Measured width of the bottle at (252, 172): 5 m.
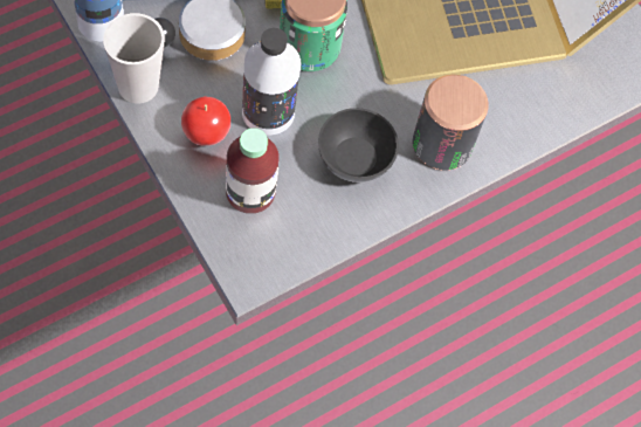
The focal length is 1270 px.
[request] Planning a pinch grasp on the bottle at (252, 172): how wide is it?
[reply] It looks closer to 0.06 m, so I'd double-check that 5 m.
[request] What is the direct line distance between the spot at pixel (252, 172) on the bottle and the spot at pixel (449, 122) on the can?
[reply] 0.23 m
